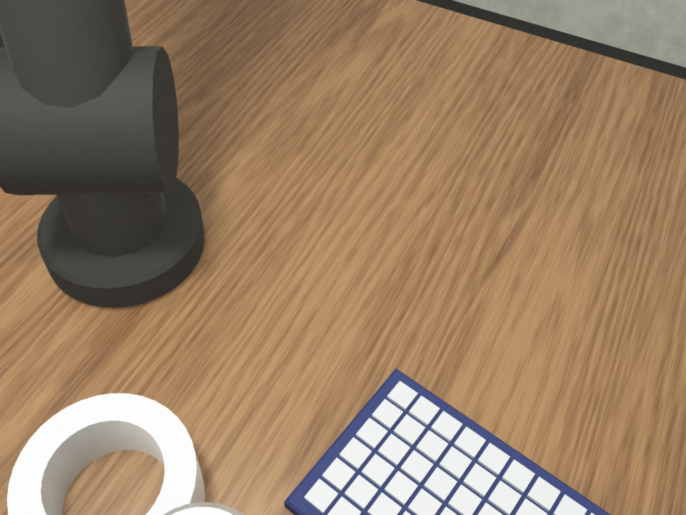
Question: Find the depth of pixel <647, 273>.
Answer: 60.9 cm.

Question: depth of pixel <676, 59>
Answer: 223.7 cm.

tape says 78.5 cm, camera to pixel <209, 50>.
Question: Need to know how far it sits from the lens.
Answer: 78.5 cm.

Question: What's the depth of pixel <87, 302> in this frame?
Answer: 55.6 cm.

